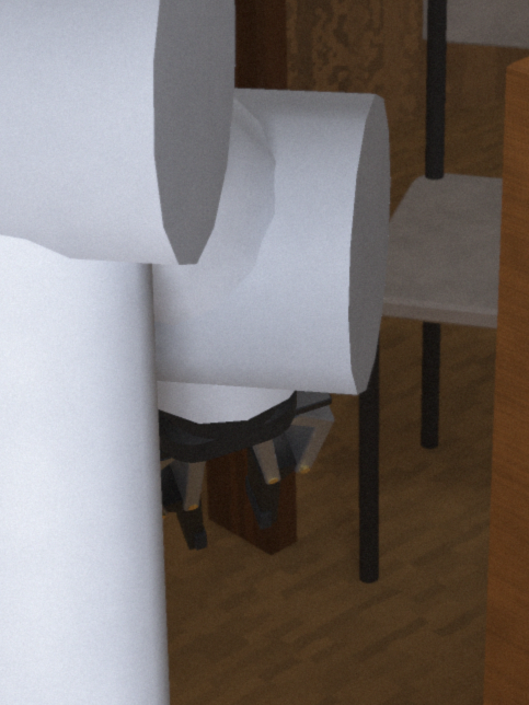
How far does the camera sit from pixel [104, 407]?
57.8 cm
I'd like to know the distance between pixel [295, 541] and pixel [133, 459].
238 cm
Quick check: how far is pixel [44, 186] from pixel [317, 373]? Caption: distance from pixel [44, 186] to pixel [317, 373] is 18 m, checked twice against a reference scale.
About 18.5 cm, going by the photo. Is 18 m a typo?
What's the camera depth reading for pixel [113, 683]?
61.5 cm
